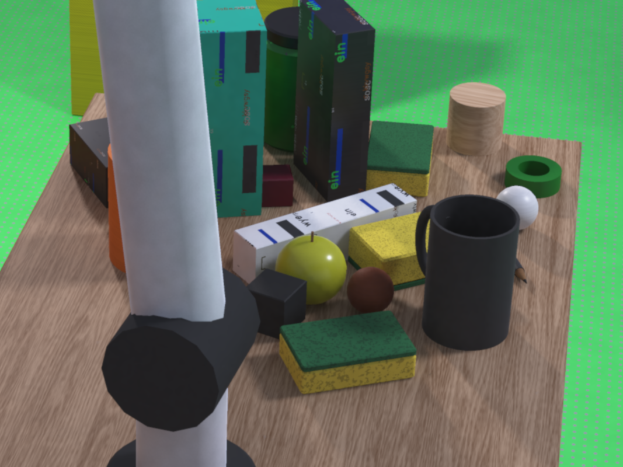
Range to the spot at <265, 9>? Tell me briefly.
Somewhere near 3.83 meters.
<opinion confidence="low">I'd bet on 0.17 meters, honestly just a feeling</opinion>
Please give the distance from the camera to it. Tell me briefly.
3.83 meters from the camera.
